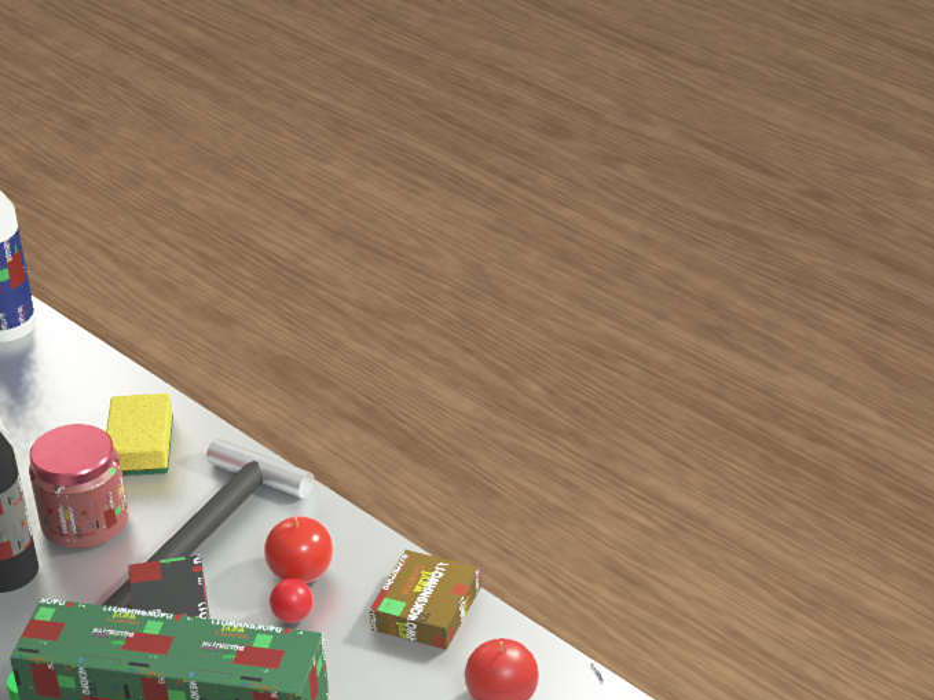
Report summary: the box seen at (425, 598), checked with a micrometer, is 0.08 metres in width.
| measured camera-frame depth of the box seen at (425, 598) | 1.74 metres. |
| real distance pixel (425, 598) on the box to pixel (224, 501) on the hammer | 0.24 metres. |
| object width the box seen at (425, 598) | 0.08 metres. |
